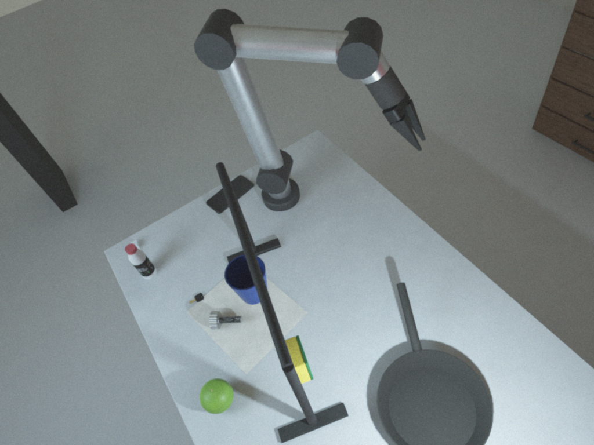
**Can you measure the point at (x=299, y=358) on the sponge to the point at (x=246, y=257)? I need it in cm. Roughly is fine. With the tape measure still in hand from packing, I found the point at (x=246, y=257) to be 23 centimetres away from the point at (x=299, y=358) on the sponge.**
23

